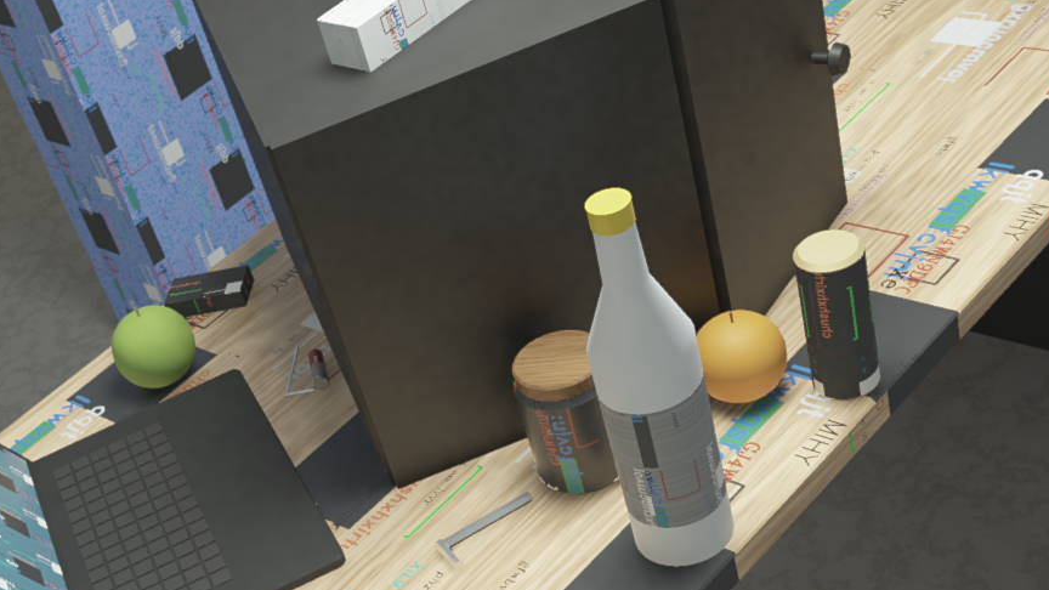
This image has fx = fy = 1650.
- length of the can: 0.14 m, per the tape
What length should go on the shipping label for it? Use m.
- 0.14 m
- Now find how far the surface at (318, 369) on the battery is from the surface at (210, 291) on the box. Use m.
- 0.22 m
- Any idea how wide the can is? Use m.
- 0.05 m
